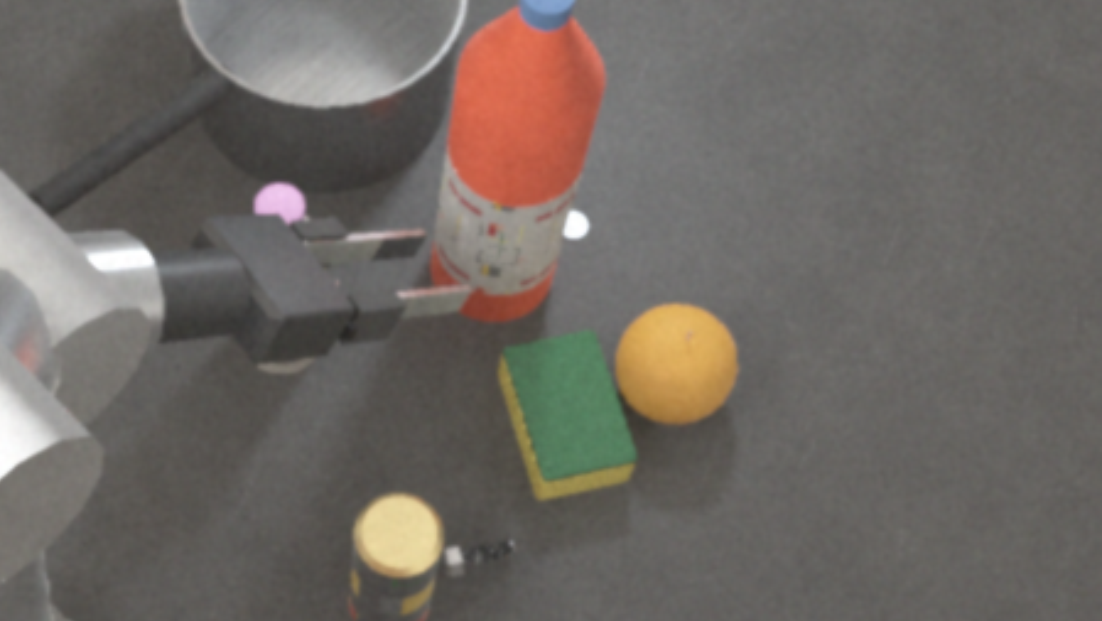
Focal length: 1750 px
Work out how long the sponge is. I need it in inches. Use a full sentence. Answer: The true length of the sponge, not its pixel size, is 4.2 in.
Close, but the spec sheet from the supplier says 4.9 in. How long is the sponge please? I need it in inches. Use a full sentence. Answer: Along its longest axis, the sponge measures 4.9 in.
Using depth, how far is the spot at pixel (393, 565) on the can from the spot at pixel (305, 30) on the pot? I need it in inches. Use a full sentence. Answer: As the crow flies, the spot at pixel (393, 565) on the can to the spot at pixel (305, 30) on the pot is 22.7 in.
